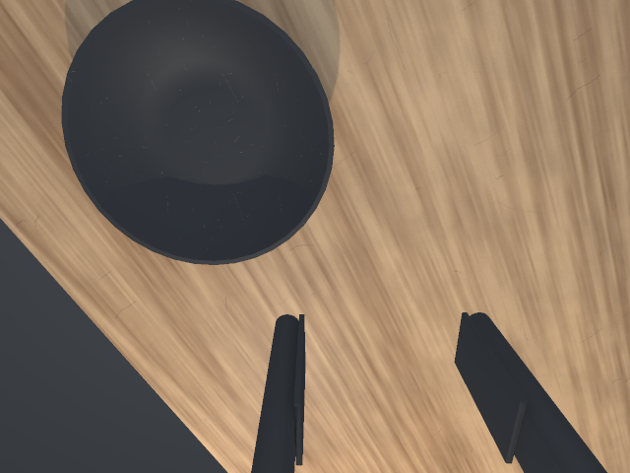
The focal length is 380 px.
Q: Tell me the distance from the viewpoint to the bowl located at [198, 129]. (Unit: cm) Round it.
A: 24 cm
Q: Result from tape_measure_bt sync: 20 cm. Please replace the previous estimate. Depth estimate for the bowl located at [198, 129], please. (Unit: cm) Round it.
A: 20 cm
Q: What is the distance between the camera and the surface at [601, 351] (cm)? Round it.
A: 28 cm
